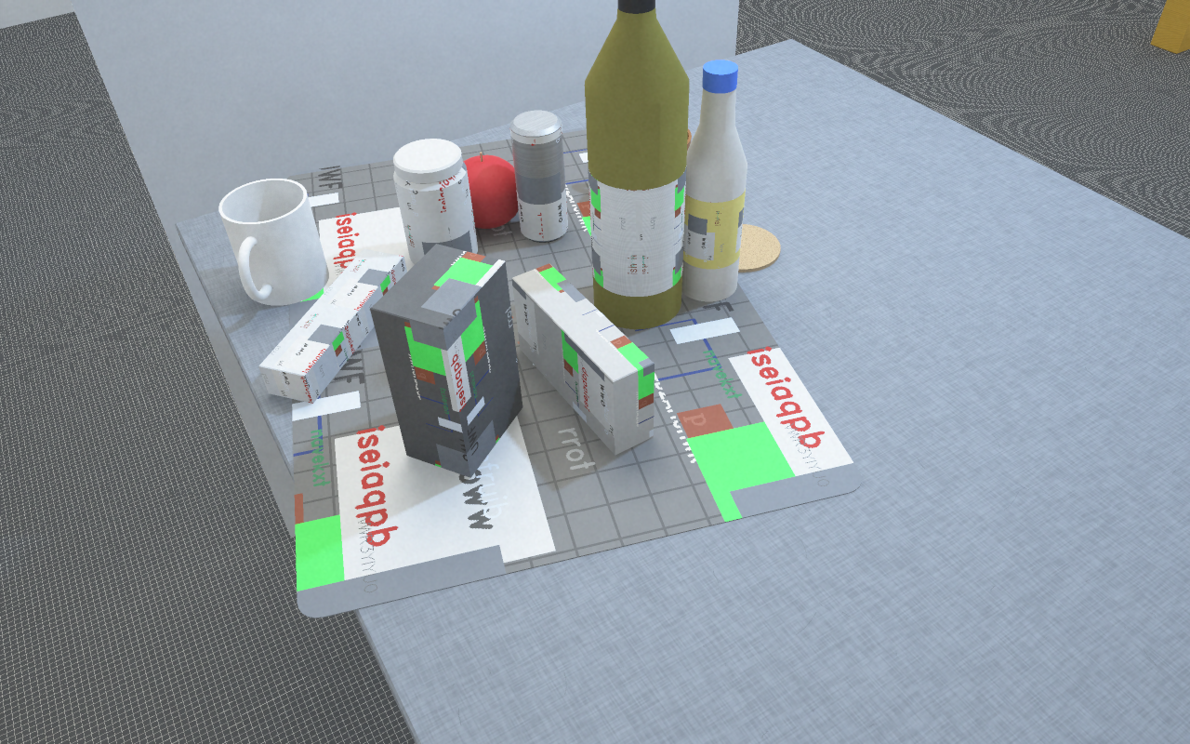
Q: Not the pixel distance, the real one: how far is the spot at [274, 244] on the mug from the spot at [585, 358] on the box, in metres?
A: approximately 0.357 m
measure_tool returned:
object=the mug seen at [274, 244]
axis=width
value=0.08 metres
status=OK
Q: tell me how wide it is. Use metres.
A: 0.08 m
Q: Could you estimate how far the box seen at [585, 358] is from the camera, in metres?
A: approximately 0.706 m
